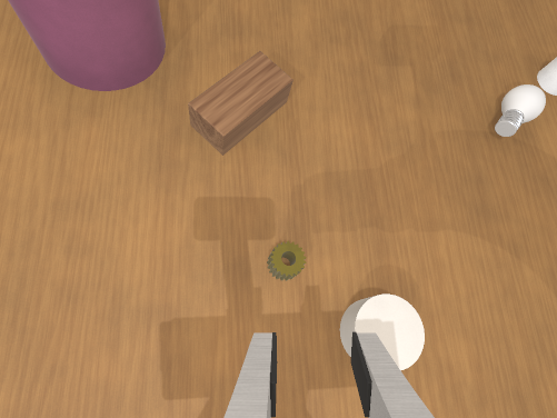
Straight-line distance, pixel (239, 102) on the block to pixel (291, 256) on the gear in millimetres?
About 113 mm.
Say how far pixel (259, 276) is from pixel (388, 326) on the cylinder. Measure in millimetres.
About 89 mm.
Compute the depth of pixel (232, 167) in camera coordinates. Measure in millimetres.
About 267 mm.
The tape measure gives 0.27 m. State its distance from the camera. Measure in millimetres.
270 mm.
